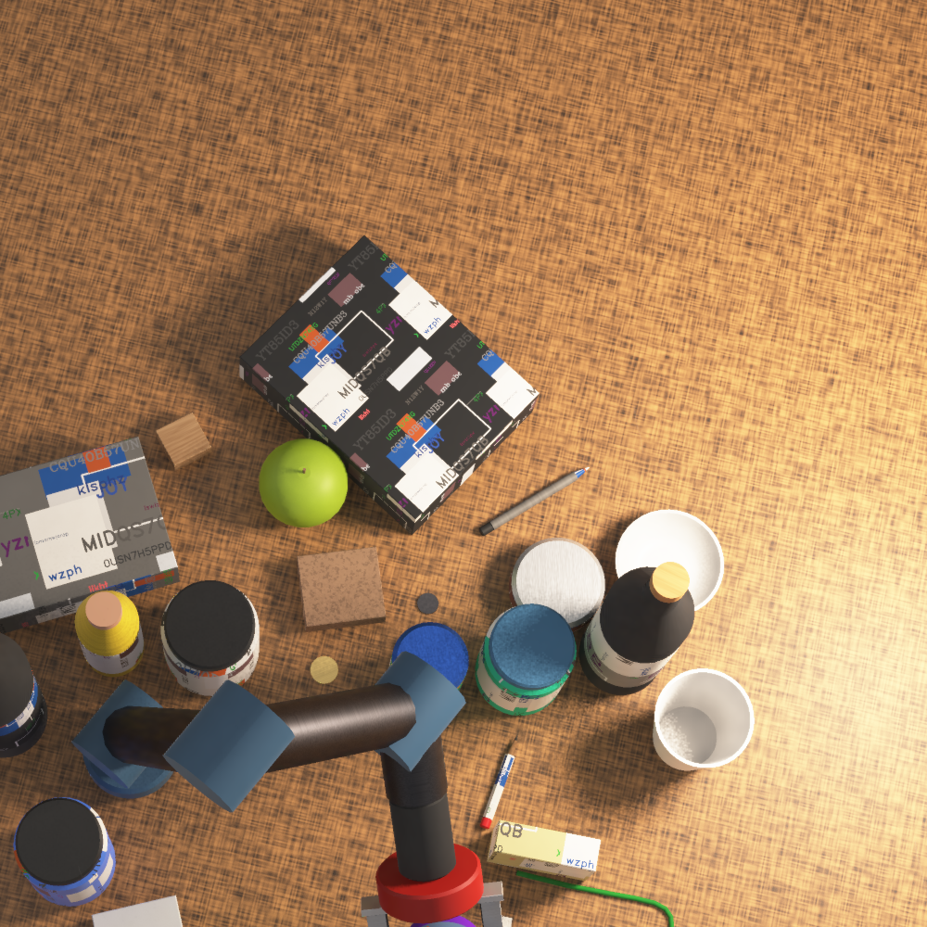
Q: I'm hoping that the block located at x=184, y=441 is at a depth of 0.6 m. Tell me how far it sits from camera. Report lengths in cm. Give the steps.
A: Real size ≈ 3.9 cm
Opposite edges: (164, 450), (202, 431)
Size in pixels = √((202 - 164)² + (450 - 431)²) = 42 px
Focal length ≈ 2590 px
Distance from the camera = focal length × real size / size in pixels = 2590 × 3.9 / 42 = 240.5 cm
